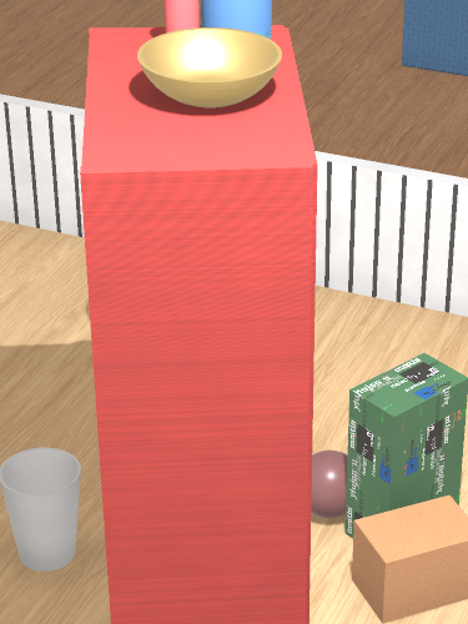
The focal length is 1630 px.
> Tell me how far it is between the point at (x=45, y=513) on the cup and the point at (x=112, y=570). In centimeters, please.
25.6 centimetres
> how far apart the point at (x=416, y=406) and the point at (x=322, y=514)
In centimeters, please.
17.3 centimetres
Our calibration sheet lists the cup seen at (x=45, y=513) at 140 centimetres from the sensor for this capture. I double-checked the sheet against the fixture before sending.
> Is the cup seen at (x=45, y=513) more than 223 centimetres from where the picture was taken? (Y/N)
N
